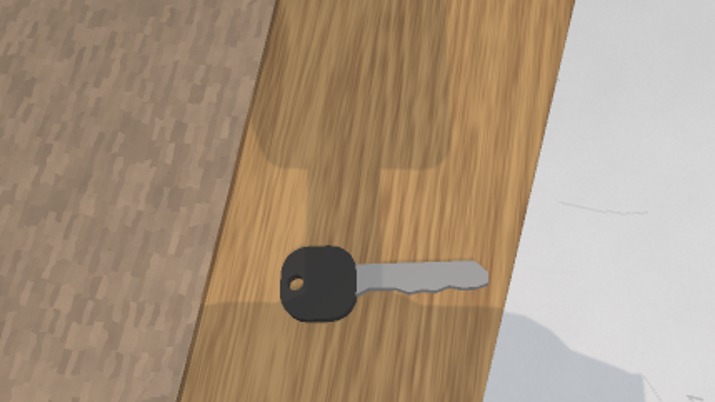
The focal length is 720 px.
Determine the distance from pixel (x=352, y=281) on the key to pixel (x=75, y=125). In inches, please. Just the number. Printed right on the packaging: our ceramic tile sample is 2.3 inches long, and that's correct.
44.3
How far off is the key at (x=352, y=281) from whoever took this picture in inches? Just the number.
6.8
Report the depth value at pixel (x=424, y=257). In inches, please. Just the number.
7
